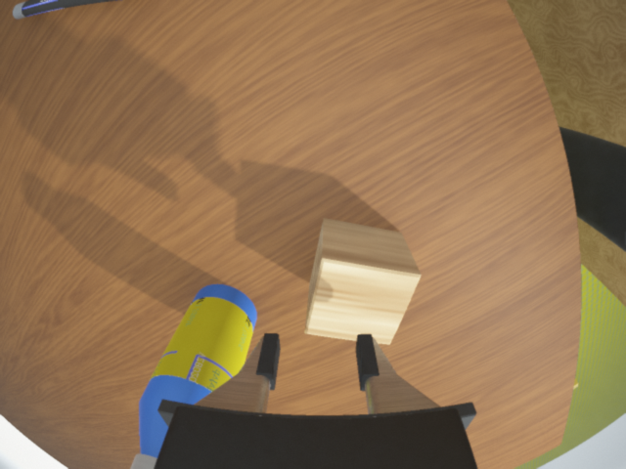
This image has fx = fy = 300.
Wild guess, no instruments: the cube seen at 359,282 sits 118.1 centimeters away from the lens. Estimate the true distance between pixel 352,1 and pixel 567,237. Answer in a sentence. I get 21.9 centimeters.
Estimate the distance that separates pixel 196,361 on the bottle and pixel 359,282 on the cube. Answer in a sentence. They're about 9.4 centimeters apart.
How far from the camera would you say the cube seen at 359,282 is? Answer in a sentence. That's 13.9 centimeters.
